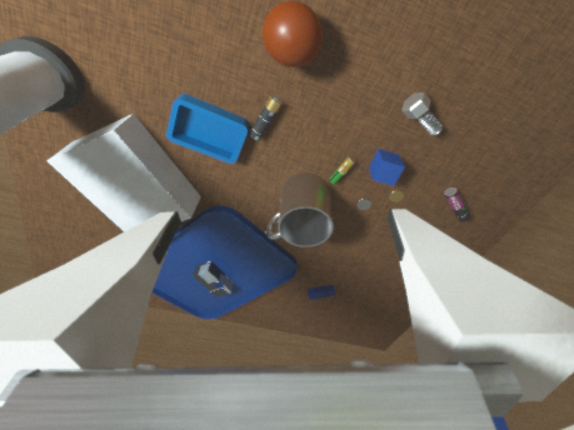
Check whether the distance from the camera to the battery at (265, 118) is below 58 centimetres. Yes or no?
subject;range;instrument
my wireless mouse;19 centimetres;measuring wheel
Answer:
yes
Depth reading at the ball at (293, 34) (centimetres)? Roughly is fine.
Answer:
30 centimetres
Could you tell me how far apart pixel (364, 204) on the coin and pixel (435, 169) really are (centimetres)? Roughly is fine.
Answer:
13 centimetres
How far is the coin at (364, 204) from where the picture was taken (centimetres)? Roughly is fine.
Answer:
52 centimetres
